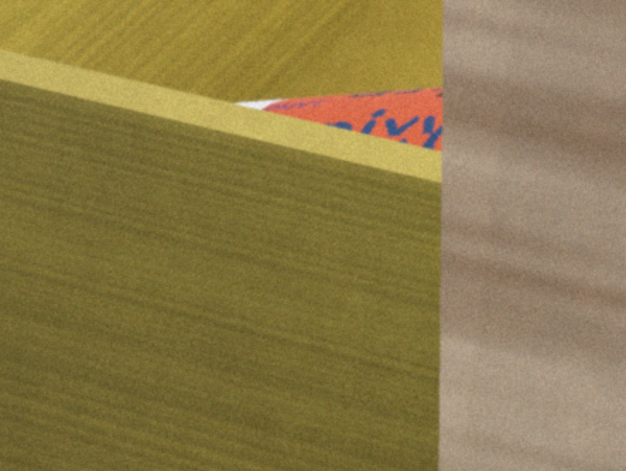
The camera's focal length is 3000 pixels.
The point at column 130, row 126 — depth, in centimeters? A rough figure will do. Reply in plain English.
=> The depth is 47 cm.
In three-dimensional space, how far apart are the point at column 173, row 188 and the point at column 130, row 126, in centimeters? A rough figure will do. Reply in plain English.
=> The distance is about 1 cm.
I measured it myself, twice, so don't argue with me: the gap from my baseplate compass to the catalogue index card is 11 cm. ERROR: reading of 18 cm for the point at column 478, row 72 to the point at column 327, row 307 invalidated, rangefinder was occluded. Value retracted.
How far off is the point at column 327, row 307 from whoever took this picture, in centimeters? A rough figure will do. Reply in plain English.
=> Roughly 47 cm from the viewpoint.
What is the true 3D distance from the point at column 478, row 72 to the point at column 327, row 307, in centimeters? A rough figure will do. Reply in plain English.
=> Close to 20 cm.
